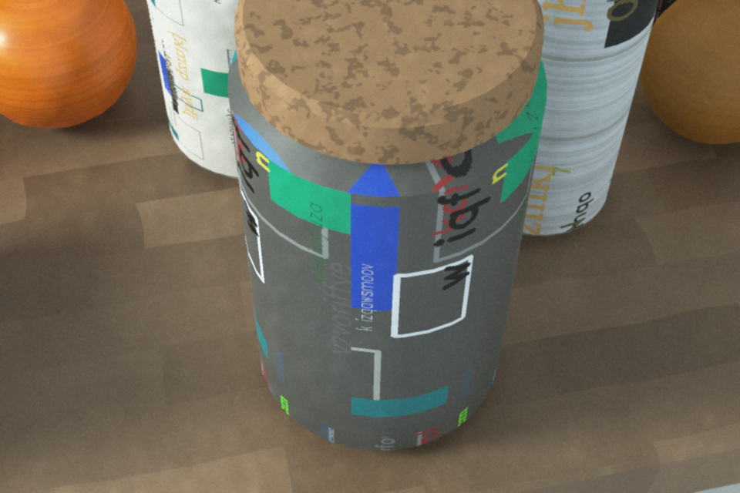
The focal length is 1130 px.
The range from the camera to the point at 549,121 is 34.6 centimetres.
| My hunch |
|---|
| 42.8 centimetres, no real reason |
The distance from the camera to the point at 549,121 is 34.6 centimetres.
